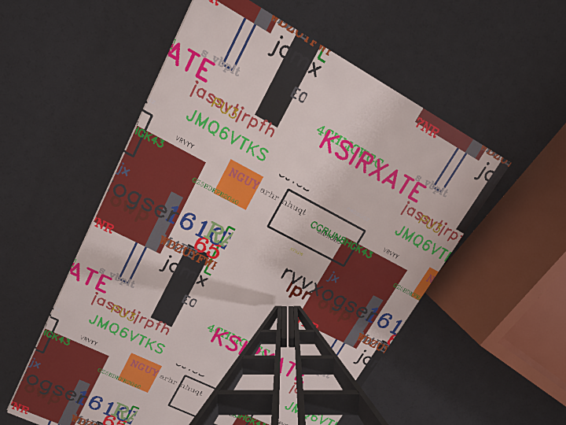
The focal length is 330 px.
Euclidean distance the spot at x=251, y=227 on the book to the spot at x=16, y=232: 4.6 inches
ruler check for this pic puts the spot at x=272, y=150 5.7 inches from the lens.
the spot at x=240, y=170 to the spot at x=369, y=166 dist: 2.3 inches
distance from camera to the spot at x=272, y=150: 5.7 inches
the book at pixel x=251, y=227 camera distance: 6 inches
